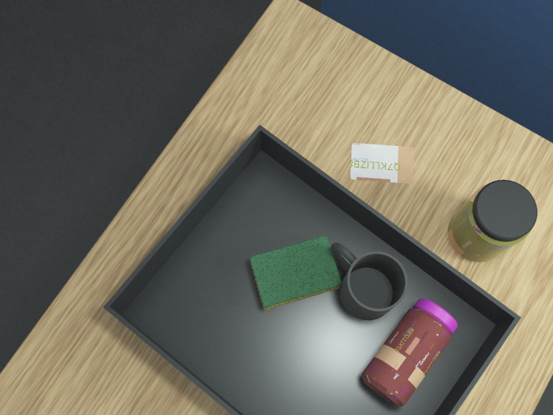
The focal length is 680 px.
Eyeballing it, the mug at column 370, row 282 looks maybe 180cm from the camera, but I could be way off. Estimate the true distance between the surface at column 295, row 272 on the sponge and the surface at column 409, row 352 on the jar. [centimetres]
17.2 cm
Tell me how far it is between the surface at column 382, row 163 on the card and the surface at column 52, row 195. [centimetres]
96.4 cm
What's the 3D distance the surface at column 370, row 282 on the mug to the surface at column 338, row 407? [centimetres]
16.3 cm
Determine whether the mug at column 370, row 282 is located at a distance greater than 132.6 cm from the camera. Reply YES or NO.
NO
